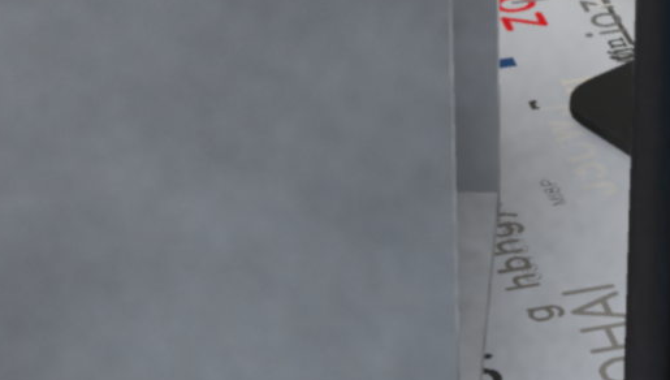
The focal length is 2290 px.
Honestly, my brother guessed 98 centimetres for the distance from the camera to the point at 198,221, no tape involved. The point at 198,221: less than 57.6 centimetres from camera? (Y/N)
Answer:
N
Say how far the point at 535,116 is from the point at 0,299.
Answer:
45.4 centimetres
